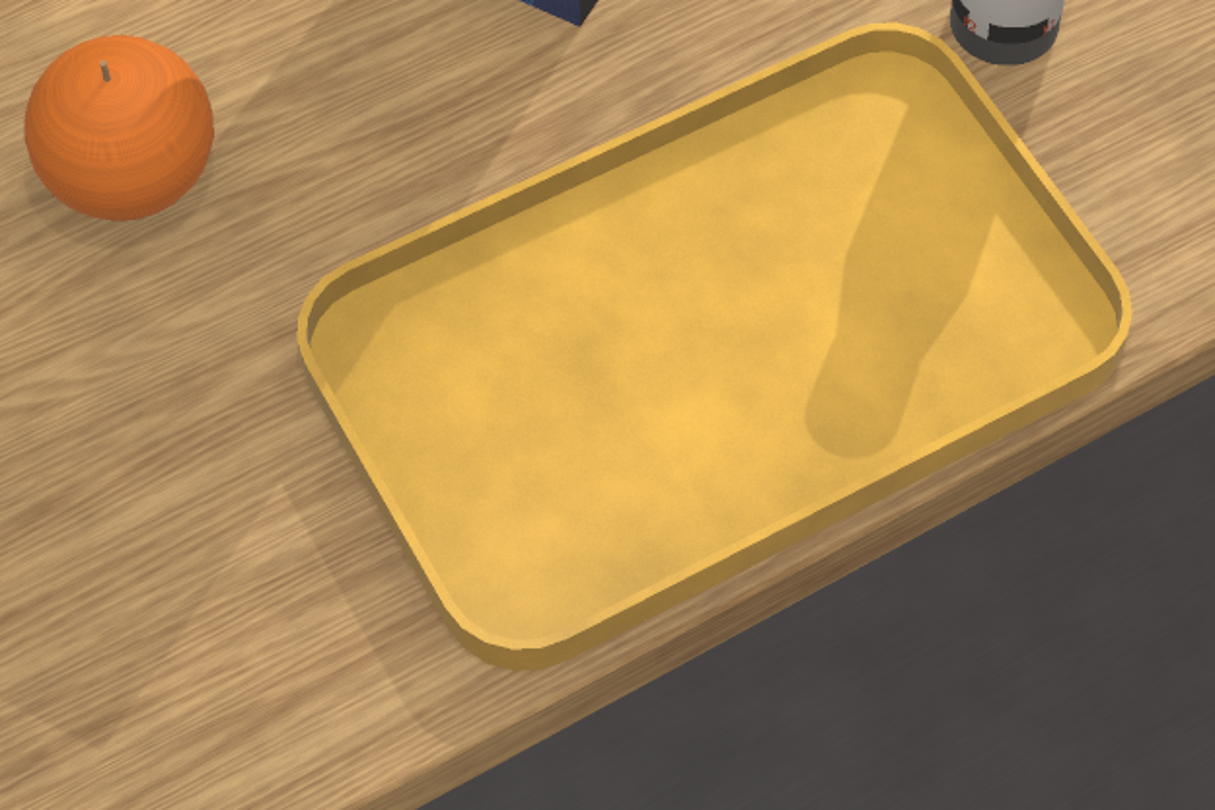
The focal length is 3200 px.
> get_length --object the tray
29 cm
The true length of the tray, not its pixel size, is 29 cm.
